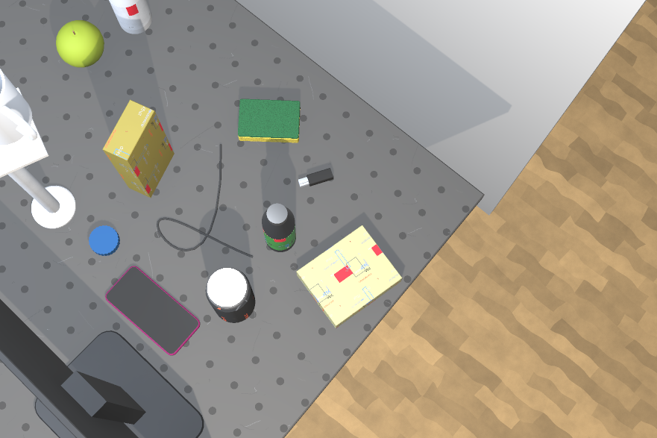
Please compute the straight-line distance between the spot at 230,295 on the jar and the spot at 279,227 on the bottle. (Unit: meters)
0.12 m
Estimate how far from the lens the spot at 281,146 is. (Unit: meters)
1.49 m
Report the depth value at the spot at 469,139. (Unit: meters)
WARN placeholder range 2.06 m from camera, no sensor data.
2.08 m
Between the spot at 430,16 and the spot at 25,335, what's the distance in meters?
0.95 m
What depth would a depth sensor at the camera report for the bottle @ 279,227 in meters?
1.33 m
